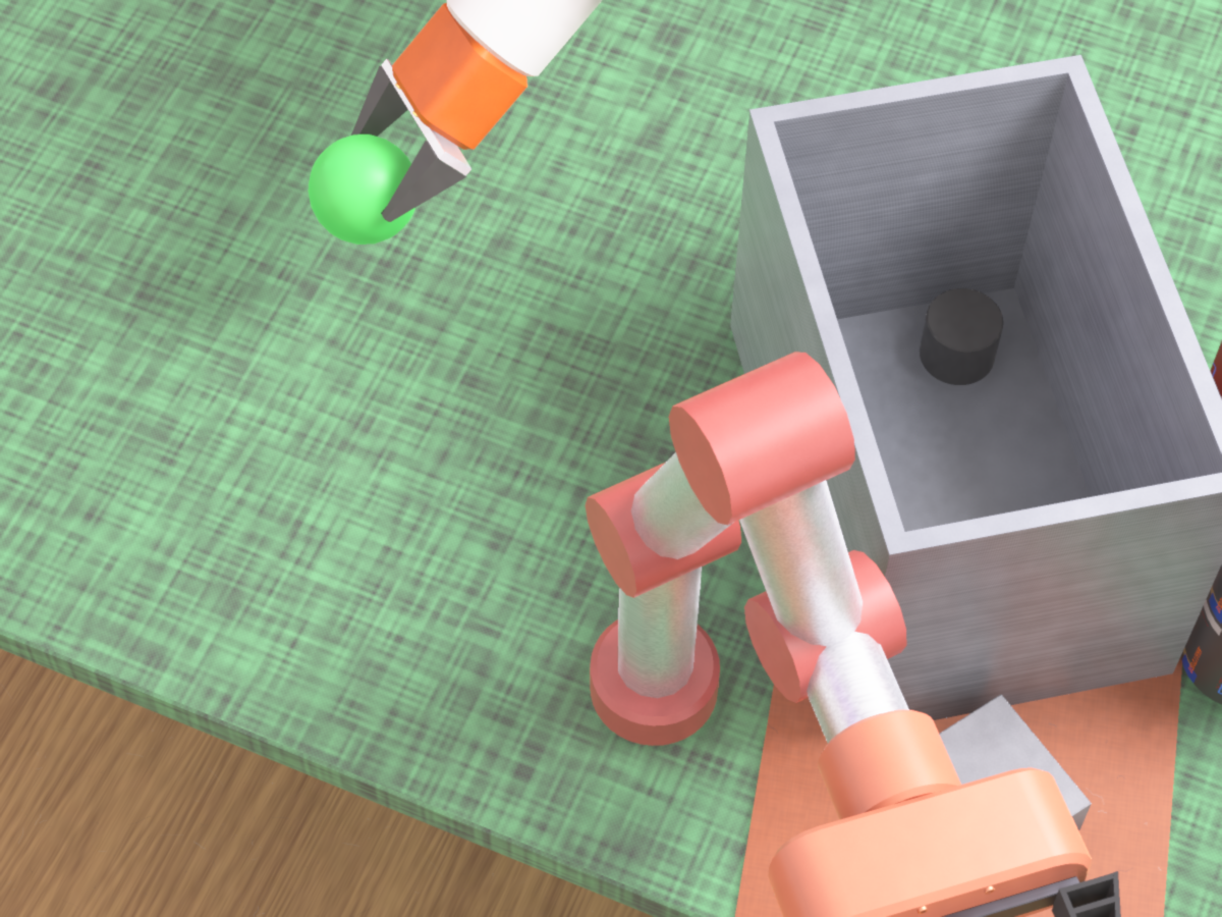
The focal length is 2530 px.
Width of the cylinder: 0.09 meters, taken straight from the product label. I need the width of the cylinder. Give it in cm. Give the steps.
Real span ≈ 9.0 cm (from the question)
Answer: 9.0 cm
